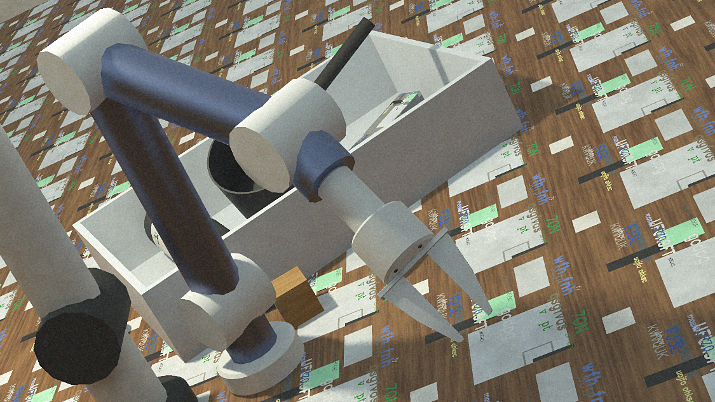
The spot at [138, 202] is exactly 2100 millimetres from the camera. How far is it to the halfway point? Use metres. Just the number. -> 1.05
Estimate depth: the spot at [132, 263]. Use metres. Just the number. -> 2.12
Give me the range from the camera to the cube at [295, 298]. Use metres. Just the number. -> 1.7
